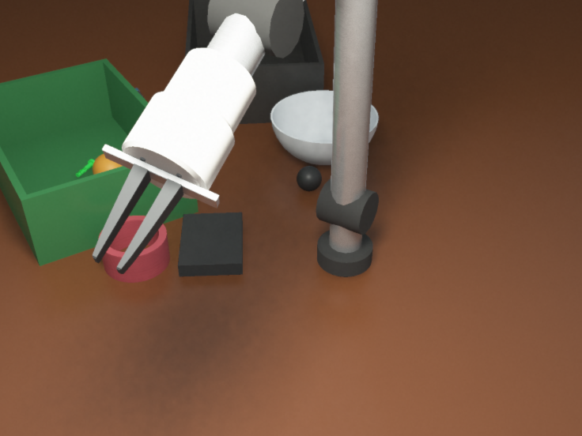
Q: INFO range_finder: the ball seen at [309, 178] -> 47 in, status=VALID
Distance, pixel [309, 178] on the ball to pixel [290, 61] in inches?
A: 20.6 in.
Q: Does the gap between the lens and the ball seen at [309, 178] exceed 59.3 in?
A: No.
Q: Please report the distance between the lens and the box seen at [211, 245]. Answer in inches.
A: 42.2 in.
